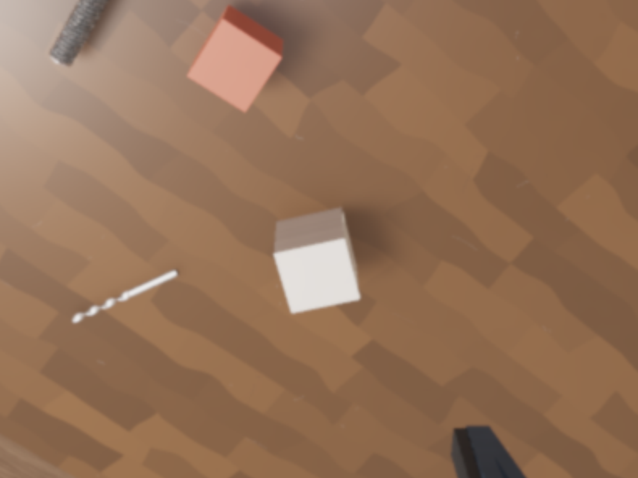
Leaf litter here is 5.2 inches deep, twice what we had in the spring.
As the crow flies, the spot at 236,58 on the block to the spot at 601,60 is 6.8 inches.
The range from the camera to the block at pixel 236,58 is 13.9 inches.
